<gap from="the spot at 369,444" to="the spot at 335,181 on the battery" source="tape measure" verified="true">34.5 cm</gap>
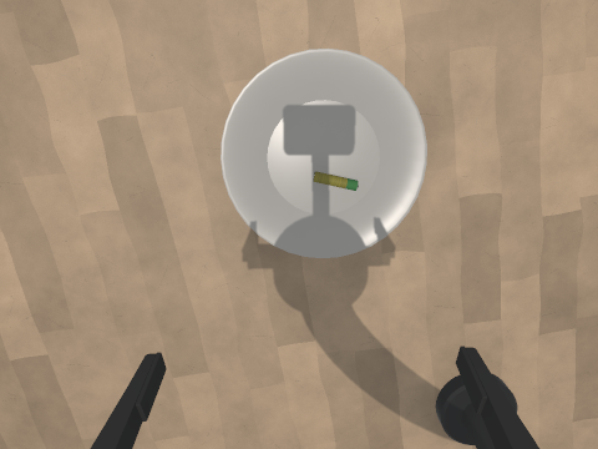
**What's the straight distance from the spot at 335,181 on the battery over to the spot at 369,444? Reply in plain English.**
34.5 cm, as you mentioned.

